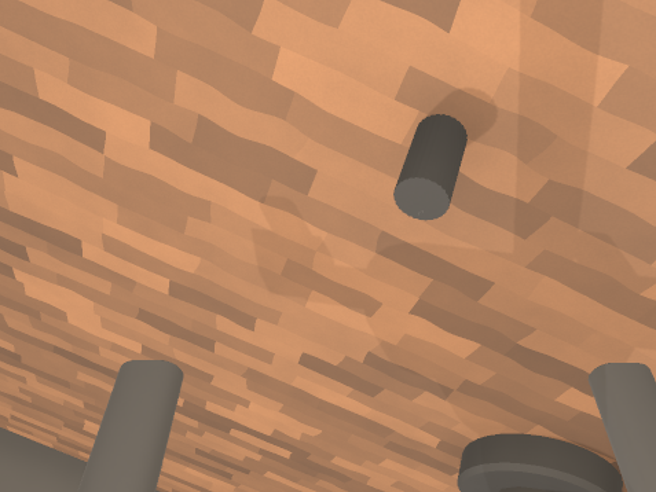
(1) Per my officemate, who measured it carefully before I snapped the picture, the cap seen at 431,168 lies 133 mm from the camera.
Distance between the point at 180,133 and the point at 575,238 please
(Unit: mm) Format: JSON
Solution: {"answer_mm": 113}
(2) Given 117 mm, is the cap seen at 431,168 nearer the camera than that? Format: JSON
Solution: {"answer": false}
